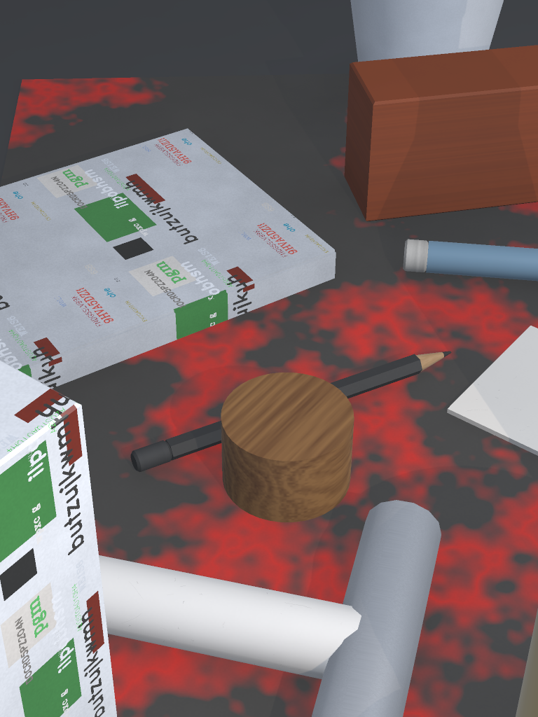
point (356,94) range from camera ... 622 millimetres
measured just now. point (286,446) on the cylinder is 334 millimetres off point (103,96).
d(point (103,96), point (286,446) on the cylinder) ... 334 millimetres
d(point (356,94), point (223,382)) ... 168 millimetres
